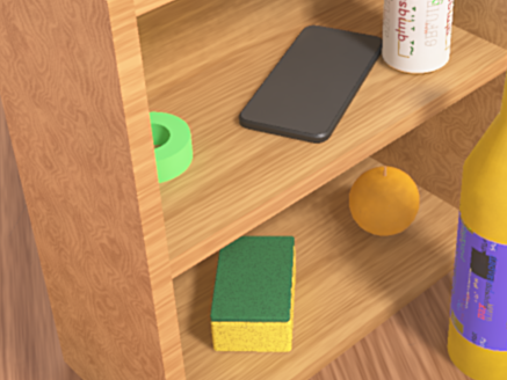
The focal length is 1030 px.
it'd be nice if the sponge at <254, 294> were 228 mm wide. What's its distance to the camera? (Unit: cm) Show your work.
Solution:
True size: about 6.5 cm
Endpoints: (214, 293), (294, 293)
Size in the image = 294 - 214 = 80 px
Depth = focal length * true size / size in the image = 1030 * 6.5 / 80 = 83.7 cm
